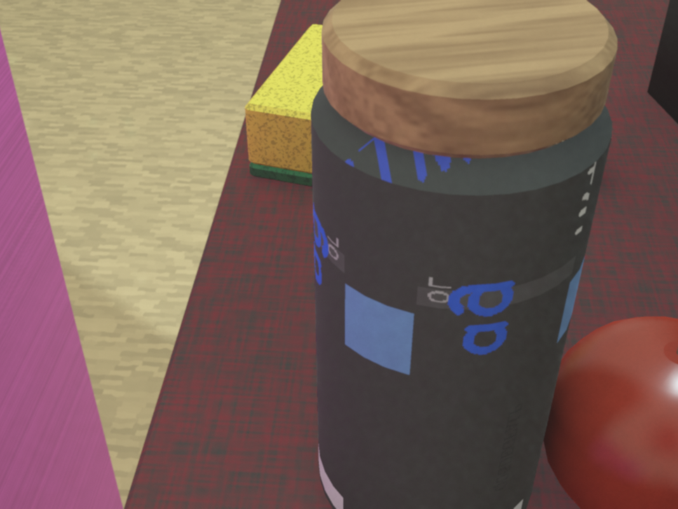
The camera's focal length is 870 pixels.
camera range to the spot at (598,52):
16 cm
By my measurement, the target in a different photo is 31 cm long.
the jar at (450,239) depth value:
16 cm
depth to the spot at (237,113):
217 cm
